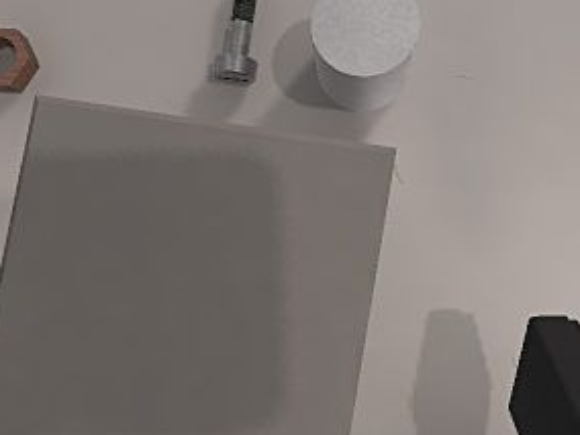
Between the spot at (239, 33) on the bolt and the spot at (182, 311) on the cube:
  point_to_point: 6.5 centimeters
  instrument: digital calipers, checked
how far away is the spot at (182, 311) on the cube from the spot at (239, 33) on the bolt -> 6.5 centimeters.
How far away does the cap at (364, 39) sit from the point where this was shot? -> About 12.8 centimeters.
